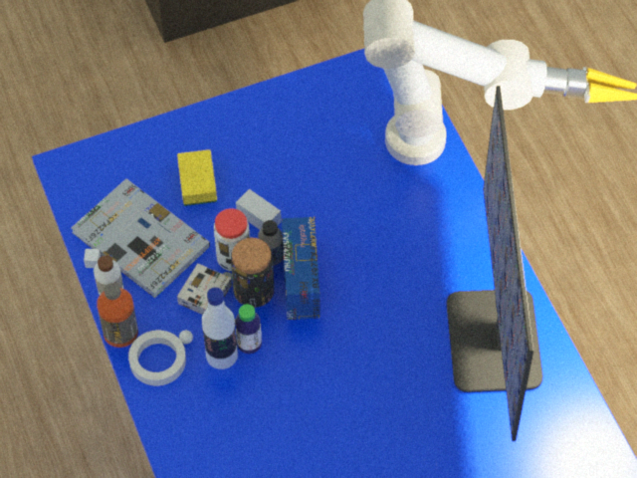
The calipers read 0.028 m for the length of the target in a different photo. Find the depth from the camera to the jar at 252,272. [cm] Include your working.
Physical span ~ 7.8 cm
Edges: (232, 273), (273, 271)
Apparent span = sqrt((273 - 232)**2 + (273 - 271)**2) = 41 px
Focal length ~ 1790 px
Distance = focal length * physical span / apparent span = 1790 * 7.8 / 41 = 340.5 cm
